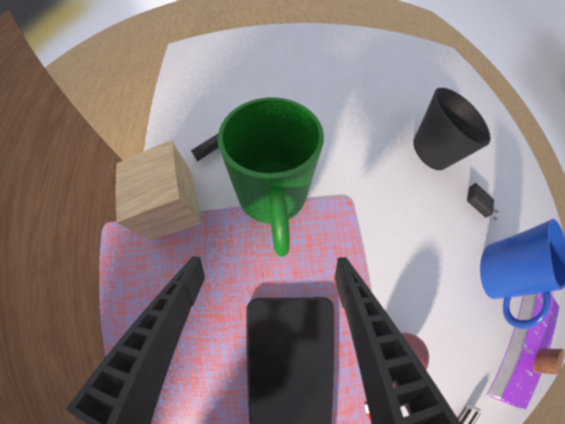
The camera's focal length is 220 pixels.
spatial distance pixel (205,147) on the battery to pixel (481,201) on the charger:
0.329 m
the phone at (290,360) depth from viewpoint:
0.152 m
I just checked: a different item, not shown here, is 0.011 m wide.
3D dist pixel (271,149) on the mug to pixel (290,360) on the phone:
0.182 m
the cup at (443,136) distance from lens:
0.179 m
